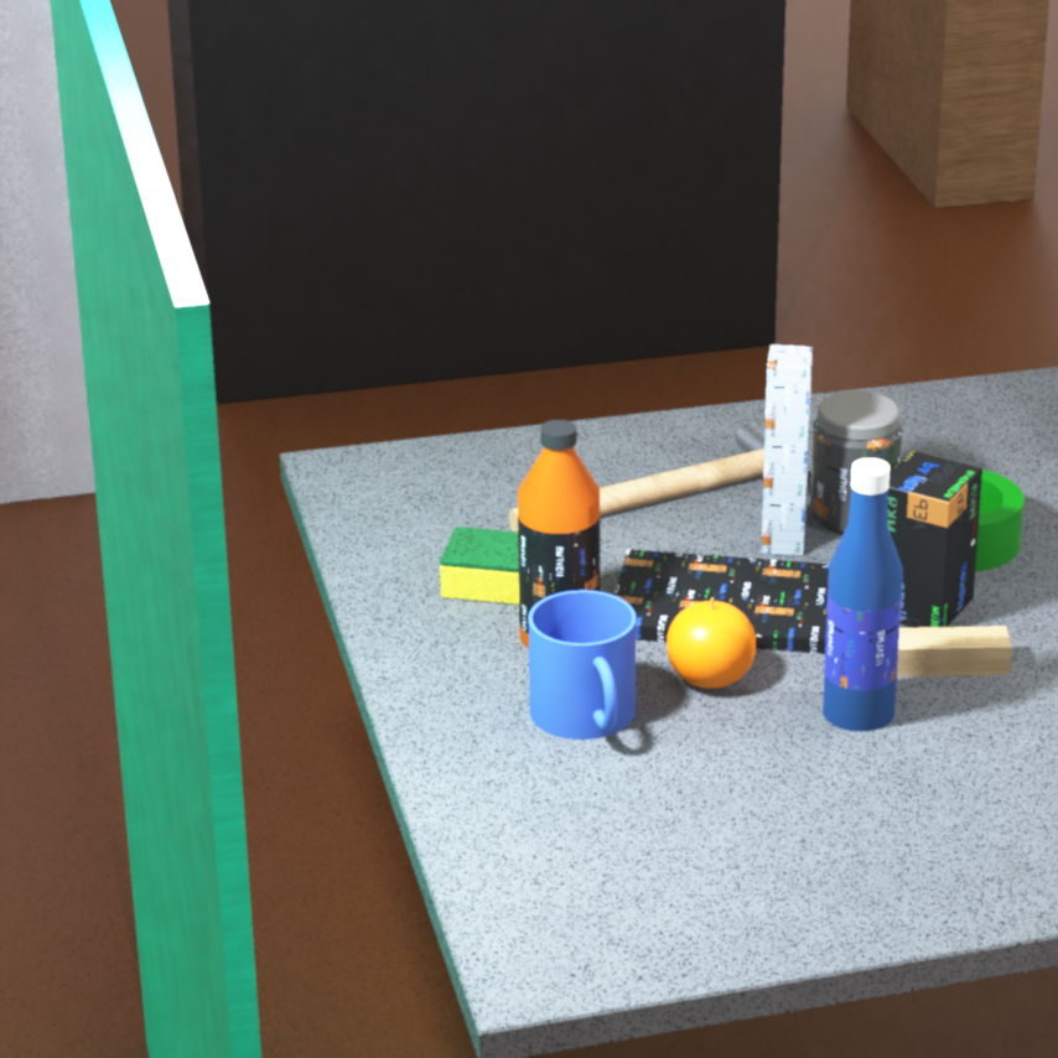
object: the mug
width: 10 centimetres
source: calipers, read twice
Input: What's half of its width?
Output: 5 centimetres
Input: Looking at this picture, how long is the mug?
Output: 15 centimetres
